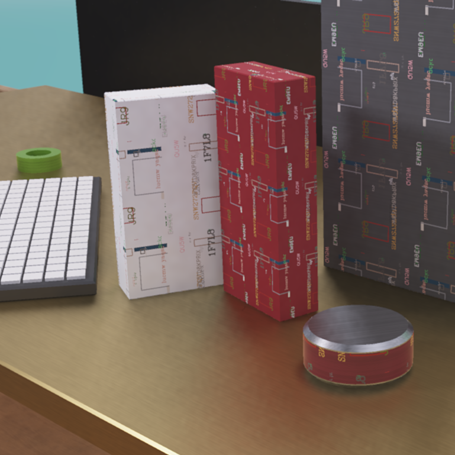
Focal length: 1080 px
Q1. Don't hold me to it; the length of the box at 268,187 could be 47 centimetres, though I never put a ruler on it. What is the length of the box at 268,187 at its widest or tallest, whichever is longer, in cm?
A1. 21.5

